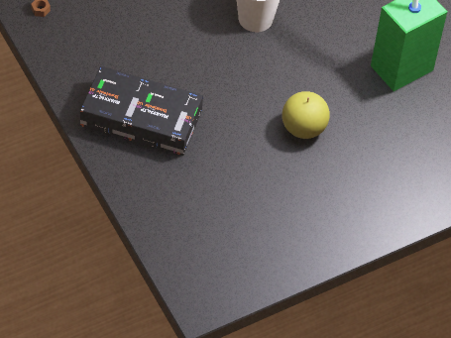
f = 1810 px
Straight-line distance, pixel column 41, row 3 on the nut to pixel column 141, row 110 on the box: 0.28 metres.
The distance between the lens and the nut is 2.79 metres.
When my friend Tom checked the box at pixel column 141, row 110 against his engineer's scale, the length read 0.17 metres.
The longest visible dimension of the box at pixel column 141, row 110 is 0.17 metres.
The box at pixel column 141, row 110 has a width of 0.1 metres.
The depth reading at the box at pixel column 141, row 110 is 2.71 metres.
